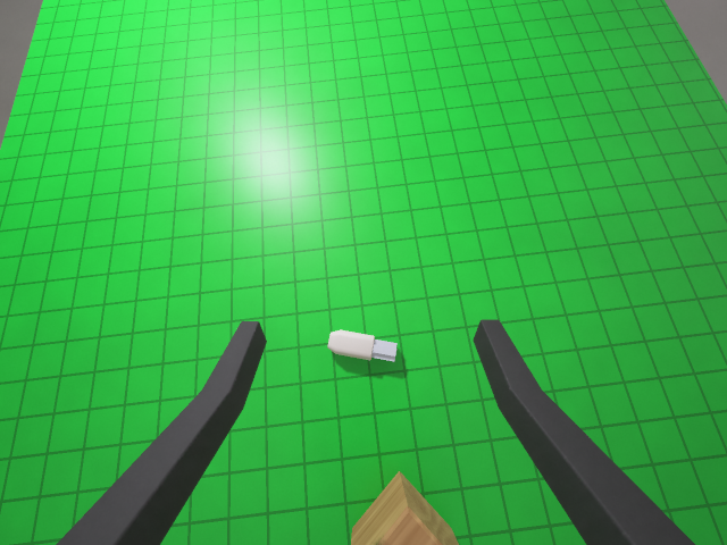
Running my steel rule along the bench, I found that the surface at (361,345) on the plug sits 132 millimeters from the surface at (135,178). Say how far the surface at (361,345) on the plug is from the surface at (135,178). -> 132 millimeters
